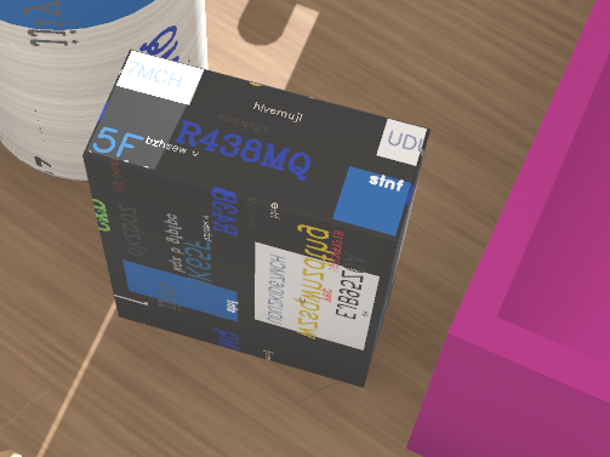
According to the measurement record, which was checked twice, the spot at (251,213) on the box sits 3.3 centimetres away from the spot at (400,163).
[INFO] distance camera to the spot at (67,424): 31.4 centimetres.
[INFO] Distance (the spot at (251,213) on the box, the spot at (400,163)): 3.3 centimetres.
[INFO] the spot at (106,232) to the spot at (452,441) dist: 9.7 centimetres.
